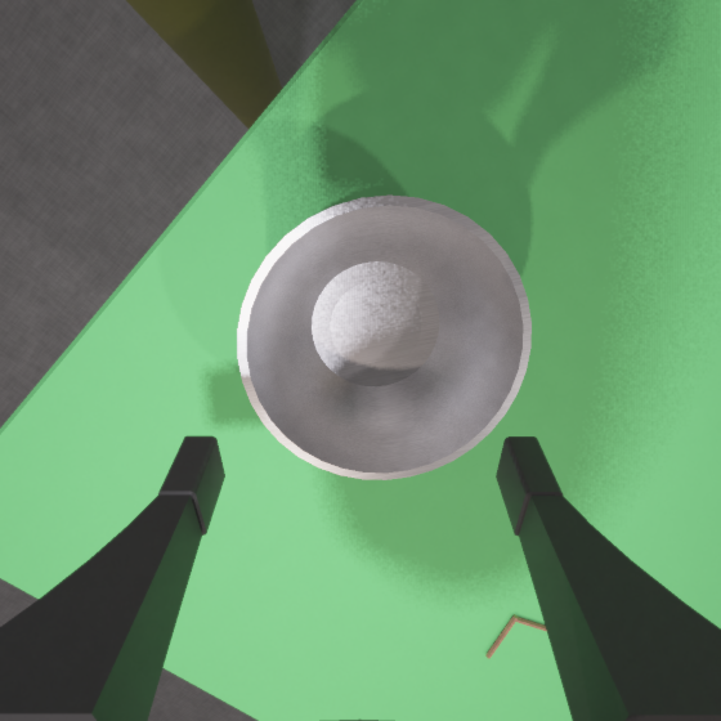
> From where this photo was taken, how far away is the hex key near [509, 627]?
I'd estimate 253 millimeters.
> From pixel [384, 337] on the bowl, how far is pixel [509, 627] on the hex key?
About 183 millimeters.
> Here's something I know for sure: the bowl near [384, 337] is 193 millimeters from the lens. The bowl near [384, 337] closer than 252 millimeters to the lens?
Yes.
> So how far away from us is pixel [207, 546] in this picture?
It's 224 millimeters away.
